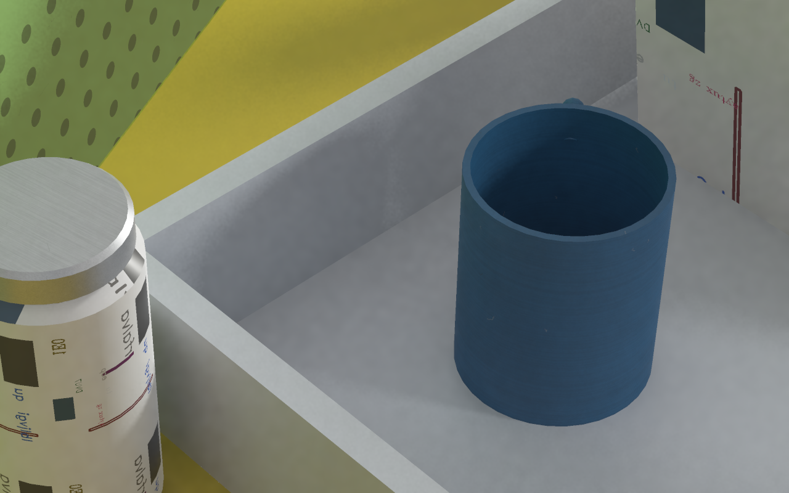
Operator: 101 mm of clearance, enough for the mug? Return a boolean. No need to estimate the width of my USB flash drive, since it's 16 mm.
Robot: True.
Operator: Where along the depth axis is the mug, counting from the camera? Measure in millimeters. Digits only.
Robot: 836
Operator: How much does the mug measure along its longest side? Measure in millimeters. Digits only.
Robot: 128
